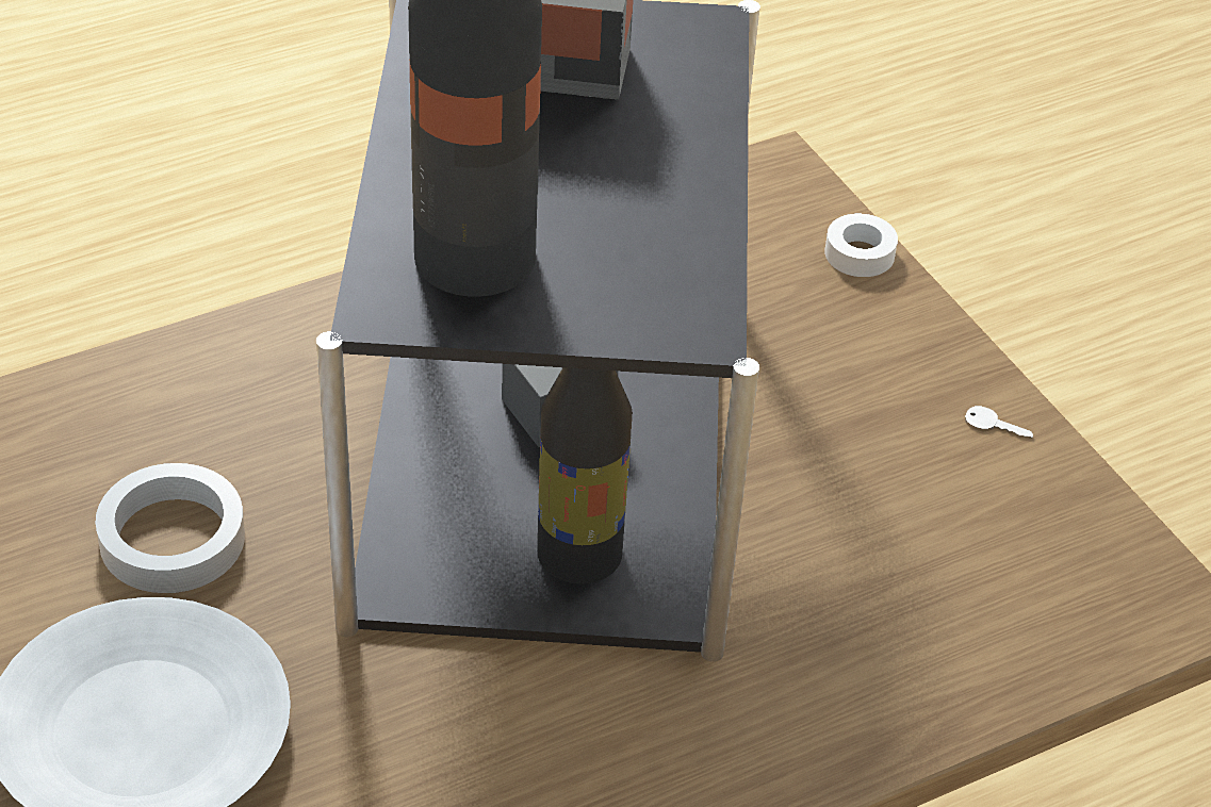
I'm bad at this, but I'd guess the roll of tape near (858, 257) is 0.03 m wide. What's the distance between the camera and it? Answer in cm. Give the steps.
Actual size ≈ 5.4 cm
Endpoints: (827, 239), (894, 250)
Size in the image = sqrt((894 - 827)^2 + (250 - 239)^2) = 68 px
Focal length ≈ 2270 px
Distance = focal length * actual size / size in the image = 2270 * 5.4 / 68 = 180.3 cm
